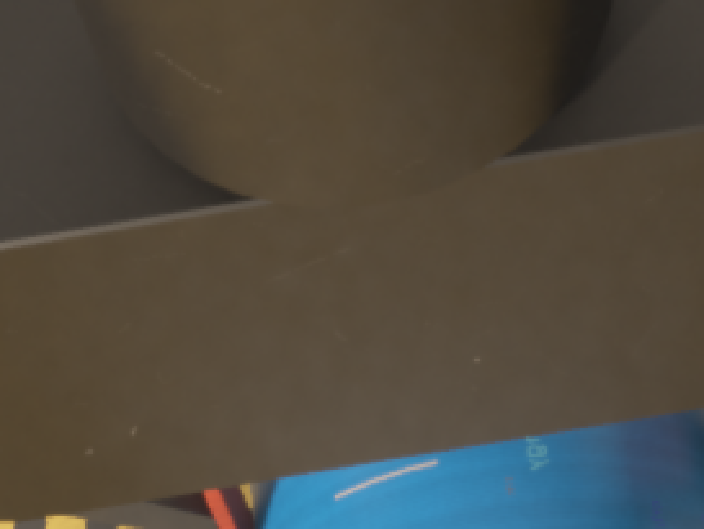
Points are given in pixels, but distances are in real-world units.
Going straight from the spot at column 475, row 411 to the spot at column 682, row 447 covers 0.067 m.
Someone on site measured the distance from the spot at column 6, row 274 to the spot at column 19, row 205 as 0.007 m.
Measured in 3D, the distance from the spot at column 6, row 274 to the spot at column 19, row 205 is 0.007 m.
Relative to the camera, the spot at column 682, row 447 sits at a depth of 0.392 m.
